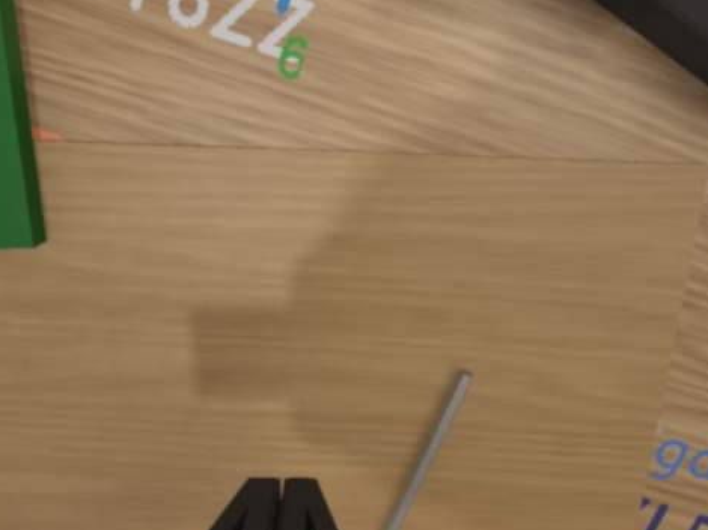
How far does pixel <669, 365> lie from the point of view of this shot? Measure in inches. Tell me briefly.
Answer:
Estimated at 6.2 in.
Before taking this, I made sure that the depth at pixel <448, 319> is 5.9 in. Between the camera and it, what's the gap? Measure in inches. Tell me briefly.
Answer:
It's 5.9 in.
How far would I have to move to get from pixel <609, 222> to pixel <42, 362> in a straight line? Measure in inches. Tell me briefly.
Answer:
It comes to 5.1 in.
